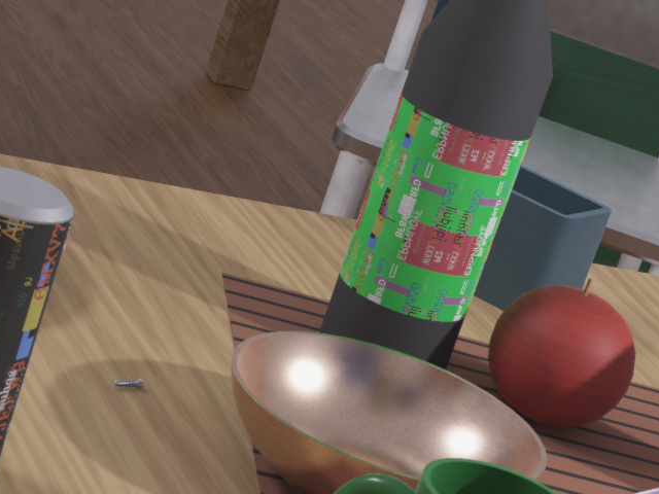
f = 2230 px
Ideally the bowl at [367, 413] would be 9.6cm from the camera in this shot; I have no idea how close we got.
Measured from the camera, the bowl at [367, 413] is 113.8cm away.
